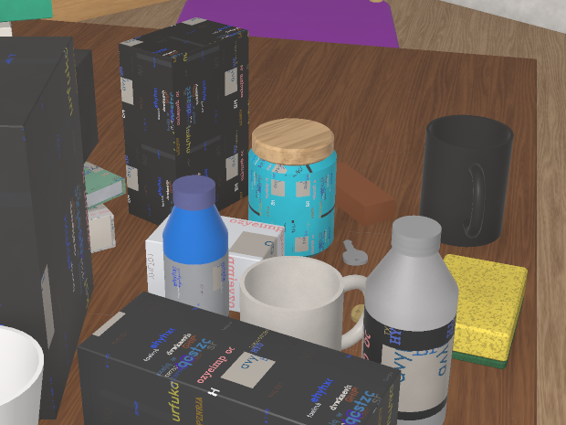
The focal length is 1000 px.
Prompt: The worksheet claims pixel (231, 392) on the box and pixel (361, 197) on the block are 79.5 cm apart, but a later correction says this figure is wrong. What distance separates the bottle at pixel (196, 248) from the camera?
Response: About 69.8 cm from the camera.

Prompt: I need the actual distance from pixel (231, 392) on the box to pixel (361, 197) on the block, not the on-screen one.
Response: My estimate is 37 cm.

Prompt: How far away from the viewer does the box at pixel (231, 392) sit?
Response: 58.7 cm.

